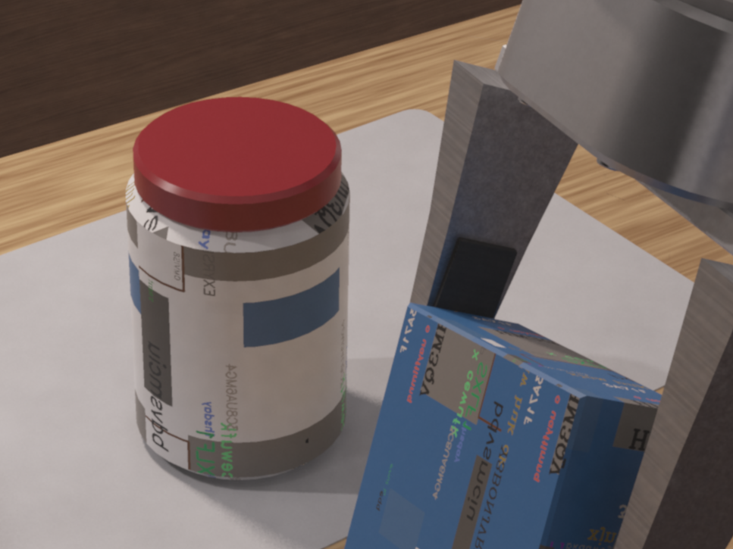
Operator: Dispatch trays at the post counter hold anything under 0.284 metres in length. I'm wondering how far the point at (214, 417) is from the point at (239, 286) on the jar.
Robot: about 0.06 metres
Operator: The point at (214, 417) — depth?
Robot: about 0.828 metres
